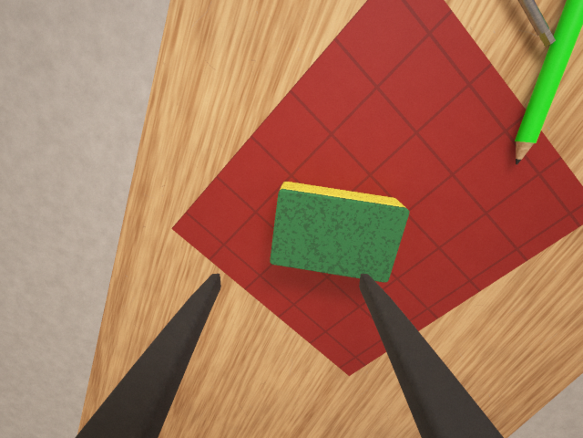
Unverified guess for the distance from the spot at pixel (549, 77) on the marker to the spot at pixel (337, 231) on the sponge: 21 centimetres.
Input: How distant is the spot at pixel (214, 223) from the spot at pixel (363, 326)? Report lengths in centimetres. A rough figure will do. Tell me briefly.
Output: Looks like 19 centimetres.
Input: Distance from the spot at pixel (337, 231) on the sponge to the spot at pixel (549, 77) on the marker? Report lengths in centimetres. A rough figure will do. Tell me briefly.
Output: ~19 centimetres
